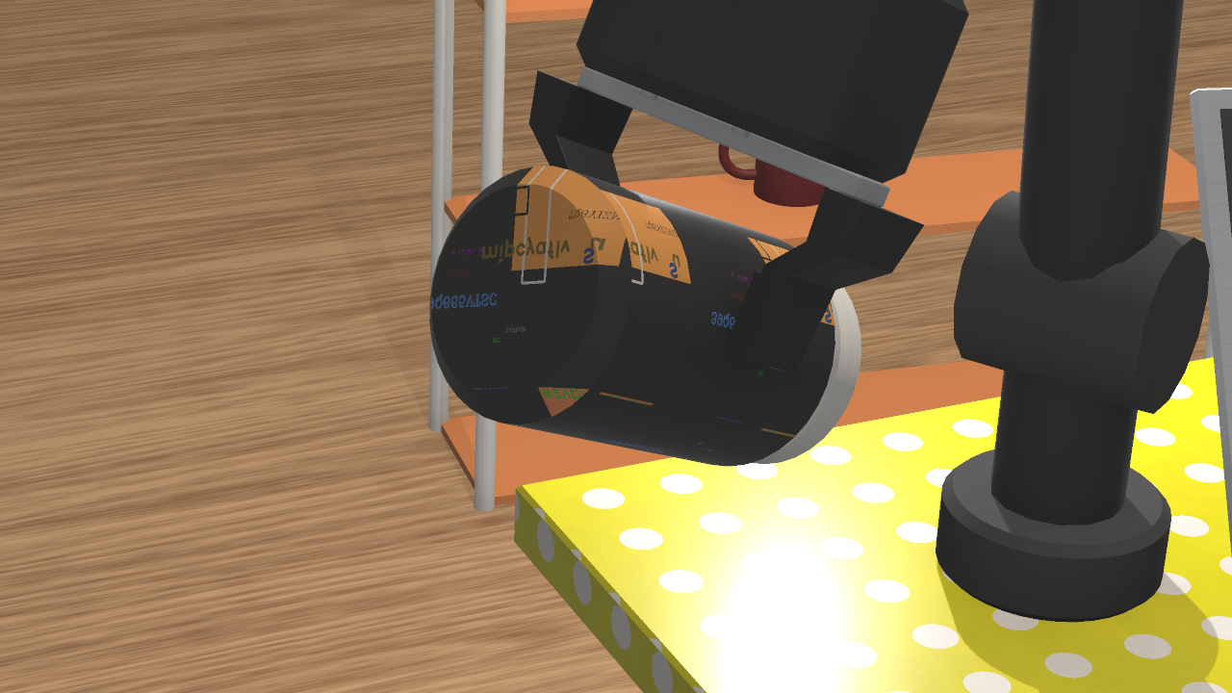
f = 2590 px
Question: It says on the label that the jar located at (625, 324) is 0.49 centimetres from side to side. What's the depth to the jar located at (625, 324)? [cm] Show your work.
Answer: 0.49 centimetres can't be right, so I'll go by the picture.
Real size ~ 6.6 cm
Edge pixels: (612, 444), (679, 206)
Size in the image = sqrt((679 - 612)**2 + (444 - 206)**2) = 247 px
Distance from the camera = focal length * real size / size in the image = 2590 * 6.6 / 247 = 69.2 cm
